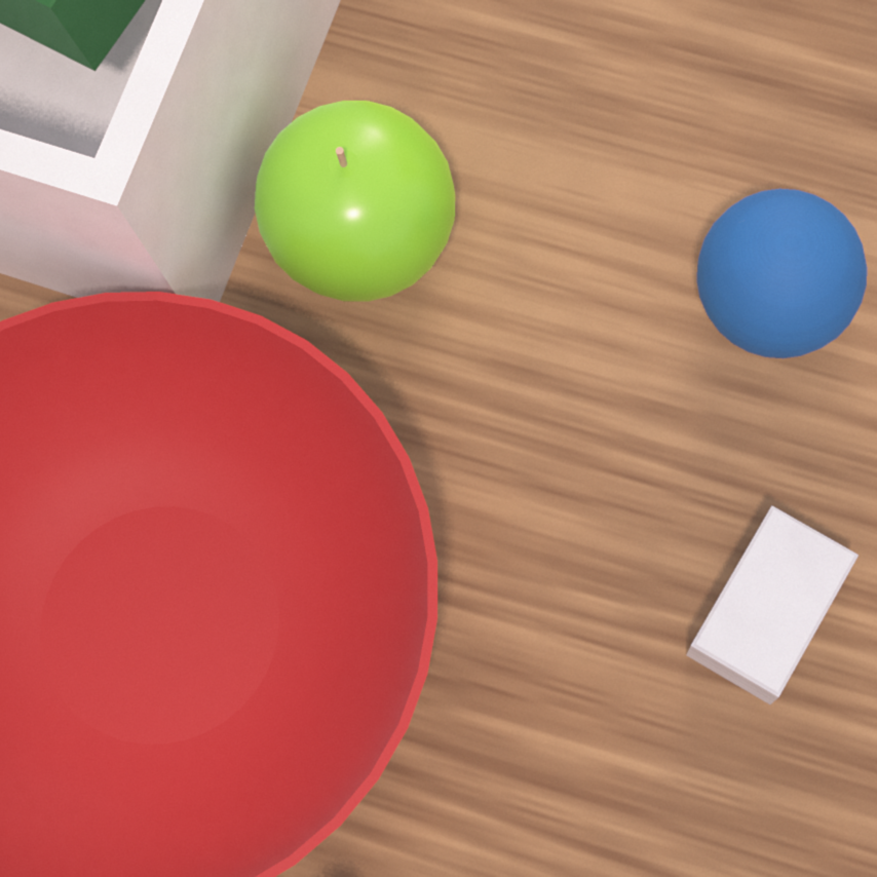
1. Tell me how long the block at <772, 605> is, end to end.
0.056 m.
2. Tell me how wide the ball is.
0.055 m.
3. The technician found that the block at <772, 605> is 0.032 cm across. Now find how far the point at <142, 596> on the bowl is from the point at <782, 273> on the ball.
0.238 m.
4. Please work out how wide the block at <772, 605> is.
I think there's been a mix-up: it looks like 0.032 m, not 0.032 cm.
